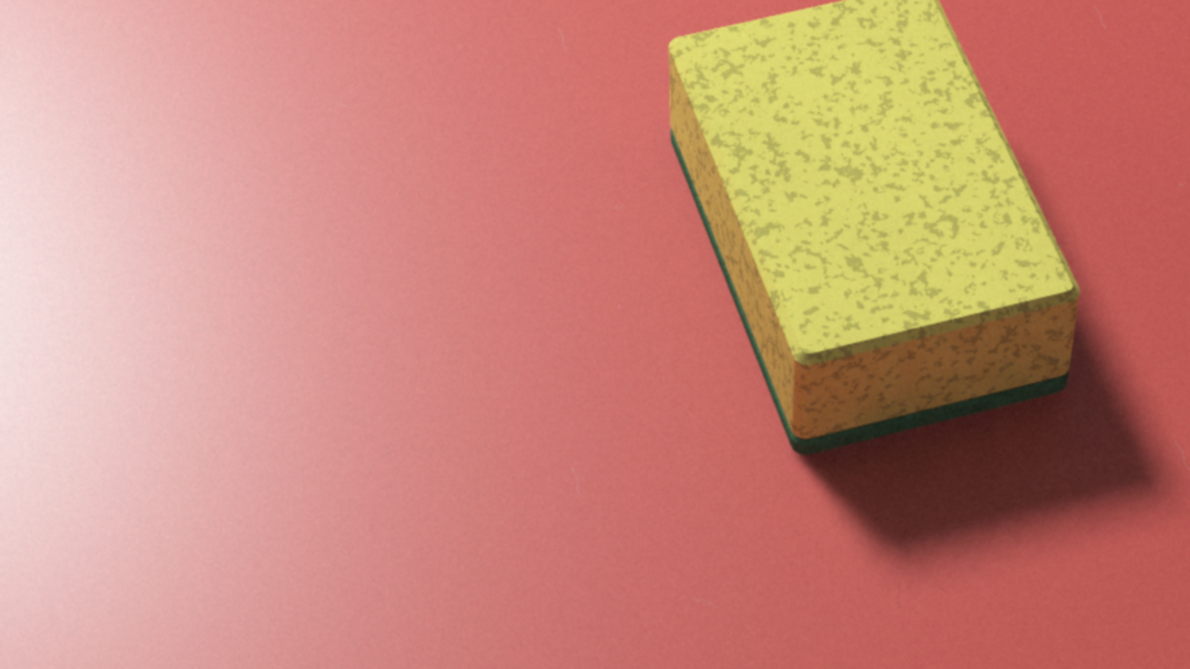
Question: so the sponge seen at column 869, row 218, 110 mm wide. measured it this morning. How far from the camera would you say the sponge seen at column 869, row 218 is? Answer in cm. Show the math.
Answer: Actual size ≈ 11.0 cm, as given
Edges: (722, 272), (1014, 157)
Size in the image = sqrt((1014 - 722)^2 + (272 - 157)^2) = 314 px
Focal length ≈ 3150 px
Depth = focal length * actual size / size in the image = 3150 * 11.0 / 314 = 110.4 cm
